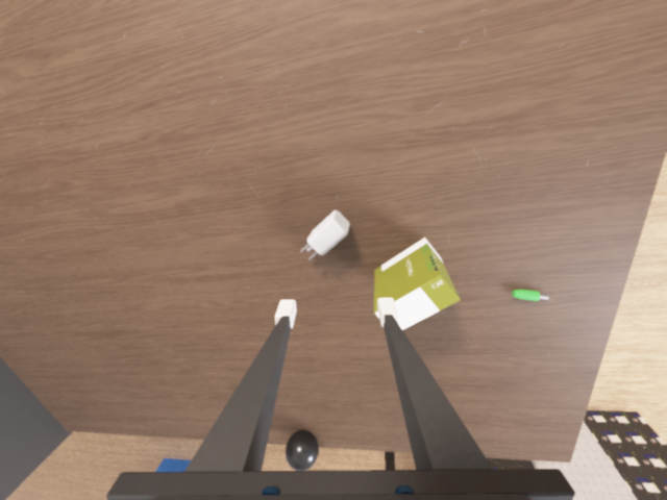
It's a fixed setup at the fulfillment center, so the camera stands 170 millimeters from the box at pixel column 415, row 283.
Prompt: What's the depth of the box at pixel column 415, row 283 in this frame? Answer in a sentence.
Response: The camera is separated from the box at pixel column 415, row 283 by 170 millimeters.

